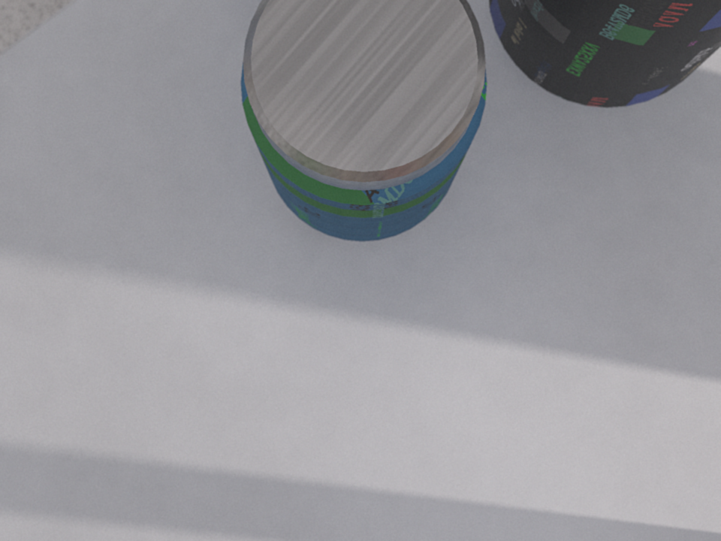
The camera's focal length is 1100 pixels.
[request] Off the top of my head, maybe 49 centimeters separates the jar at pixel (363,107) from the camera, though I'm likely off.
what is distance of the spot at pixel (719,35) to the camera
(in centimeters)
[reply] ~28.2 centimeters
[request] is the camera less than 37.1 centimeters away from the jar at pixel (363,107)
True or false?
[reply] true
